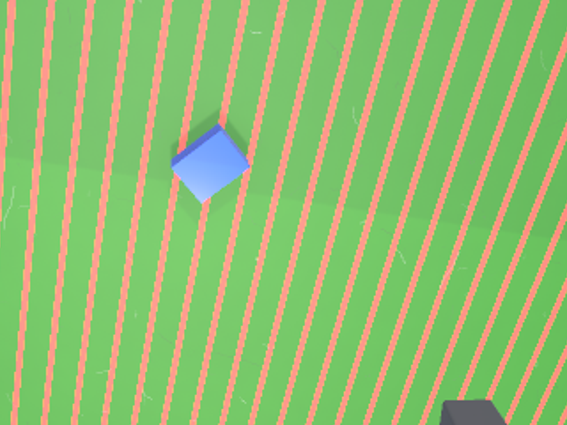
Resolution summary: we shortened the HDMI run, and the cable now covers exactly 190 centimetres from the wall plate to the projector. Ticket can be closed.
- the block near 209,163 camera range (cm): 43
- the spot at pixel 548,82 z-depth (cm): 45
